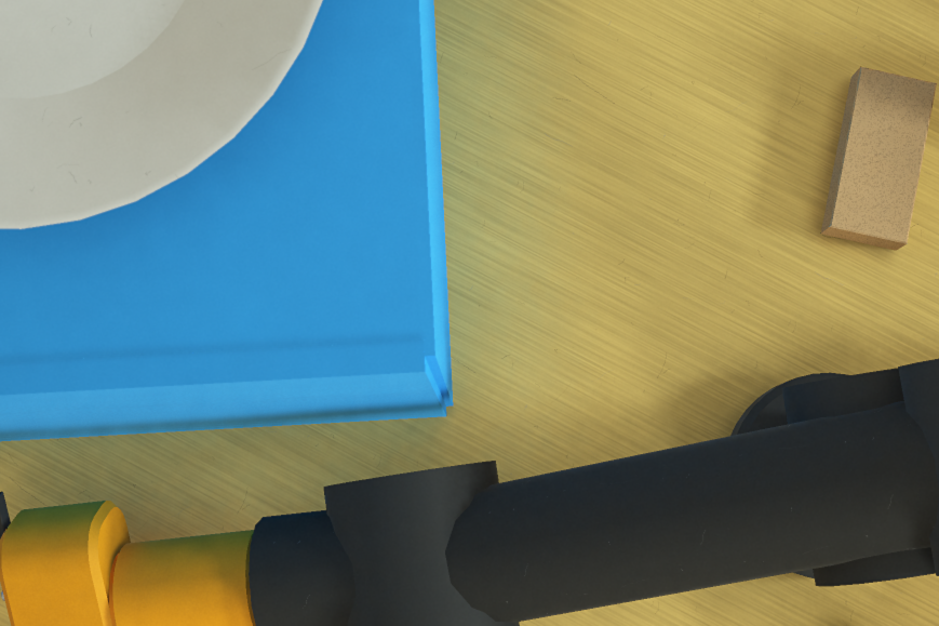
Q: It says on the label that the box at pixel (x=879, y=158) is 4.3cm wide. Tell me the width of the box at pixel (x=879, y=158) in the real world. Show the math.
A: Real span ~ 4.3 cm, as given
So the width is 4.3 cm.
